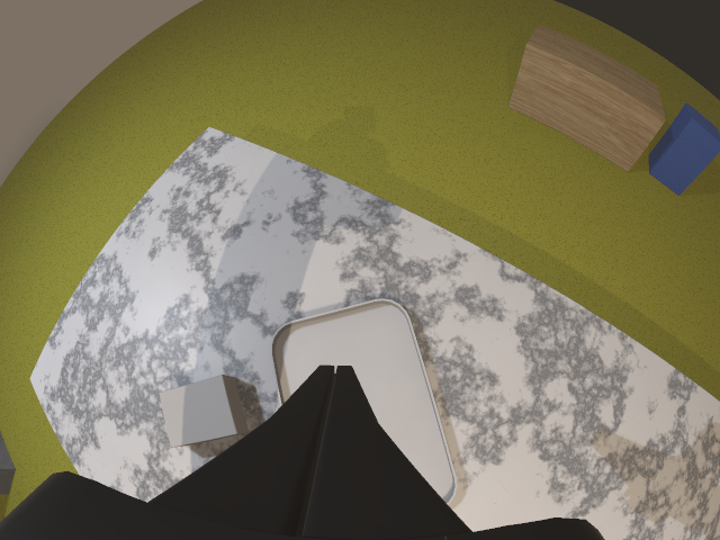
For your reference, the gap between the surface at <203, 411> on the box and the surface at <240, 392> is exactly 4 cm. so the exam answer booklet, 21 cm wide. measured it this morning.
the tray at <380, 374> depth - 26 cm
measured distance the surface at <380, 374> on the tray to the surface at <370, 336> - 3 cm
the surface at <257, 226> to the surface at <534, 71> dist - 107 cm
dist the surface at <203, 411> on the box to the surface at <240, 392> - 4 cm
